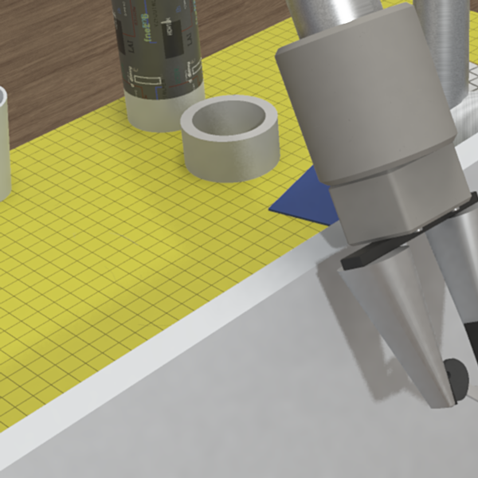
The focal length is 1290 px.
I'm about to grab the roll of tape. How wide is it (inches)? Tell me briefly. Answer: Approximately 3.8 inches.
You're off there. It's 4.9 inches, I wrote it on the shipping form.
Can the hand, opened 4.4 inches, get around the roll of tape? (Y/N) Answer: N
